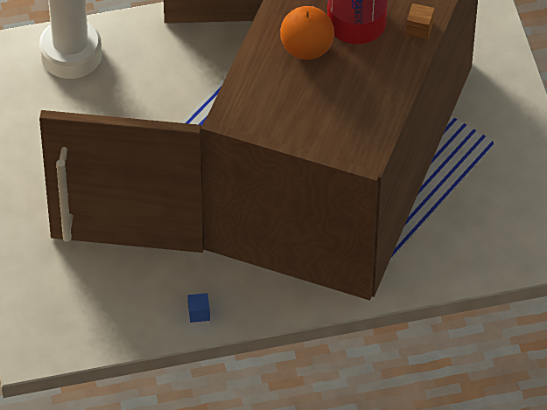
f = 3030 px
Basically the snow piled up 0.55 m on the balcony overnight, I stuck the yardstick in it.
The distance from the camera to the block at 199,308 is 3.9 m.
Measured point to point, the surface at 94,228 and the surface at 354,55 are 0.42 m apart.
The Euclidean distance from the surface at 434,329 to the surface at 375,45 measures 1.14 m.
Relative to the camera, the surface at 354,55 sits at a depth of 3.85 m.
